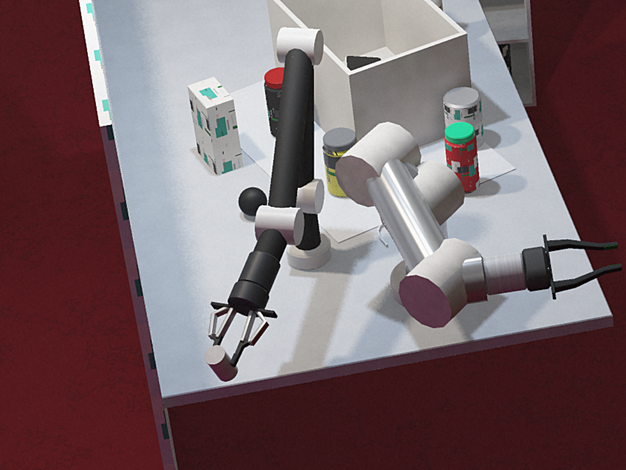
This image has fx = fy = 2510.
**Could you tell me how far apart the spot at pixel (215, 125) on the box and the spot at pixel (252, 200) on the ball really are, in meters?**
Around 0.19 m, point to point.

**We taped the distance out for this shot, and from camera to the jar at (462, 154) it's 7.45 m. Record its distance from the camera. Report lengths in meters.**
The depth is 7.45 m.

